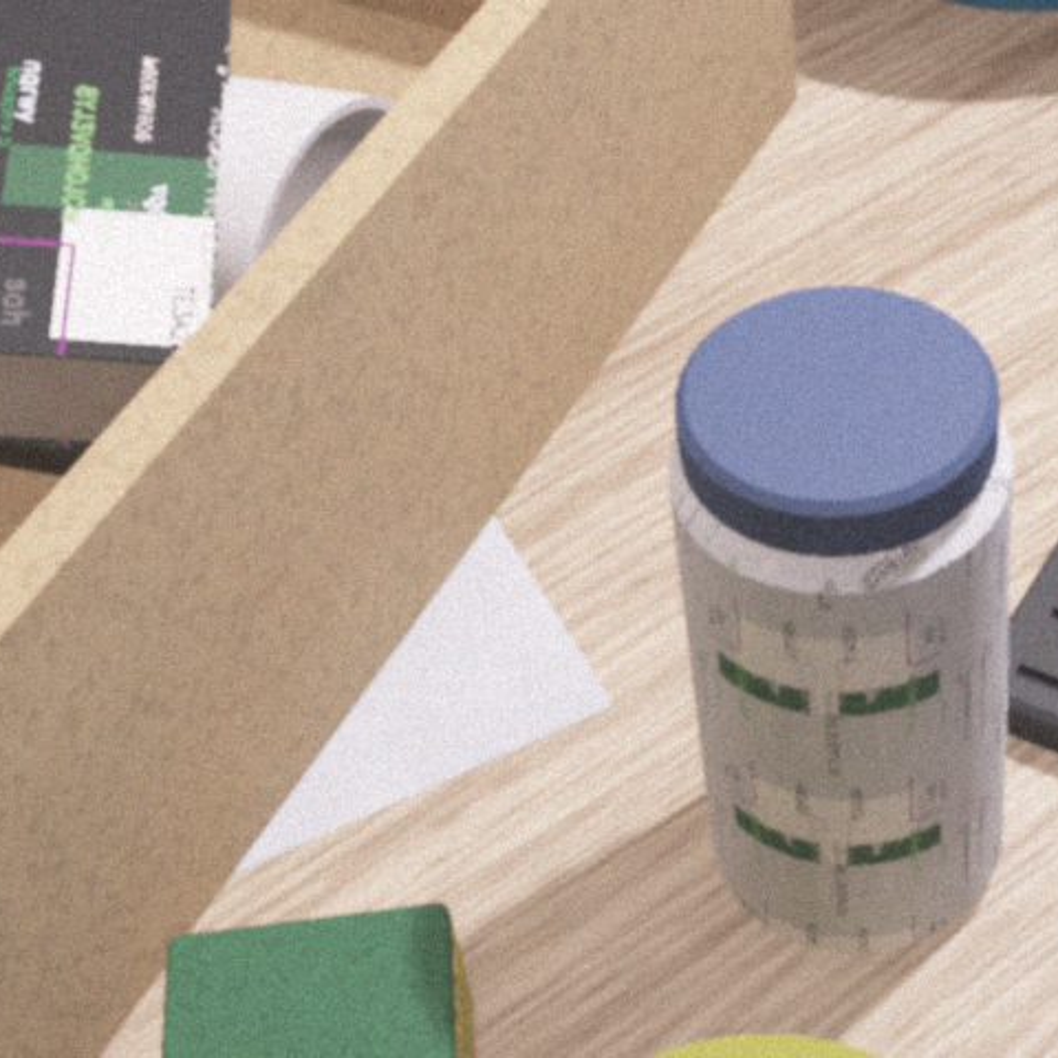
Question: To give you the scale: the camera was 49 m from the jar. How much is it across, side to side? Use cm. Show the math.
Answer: 49 m can't be right, so I'll go by the picture.
Depth ≈ 49.2 cm
Opposite edges: (686, 618), (1008, 618)
Span in pixels = 1008 - 686 = 322 px
Focal length ≈ 2520 px
Real span = depth · span in pixels / focal length = 49.2 · 322 / 2520 = 6.3 cm
